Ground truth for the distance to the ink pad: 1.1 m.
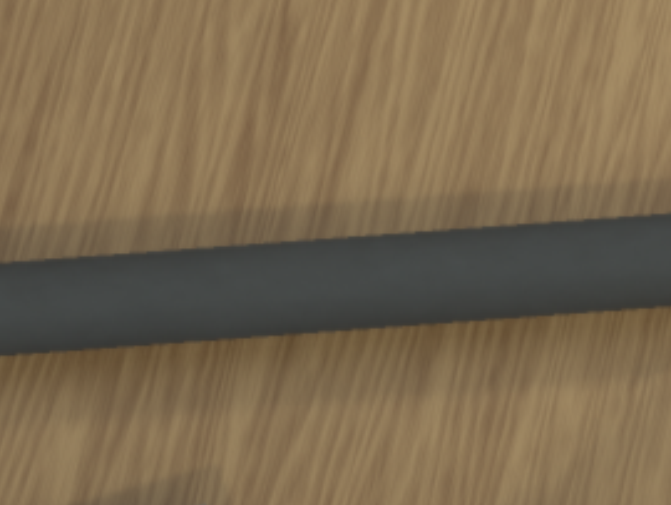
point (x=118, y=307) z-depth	0.941 m.
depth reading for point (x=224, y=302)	0.942 m.
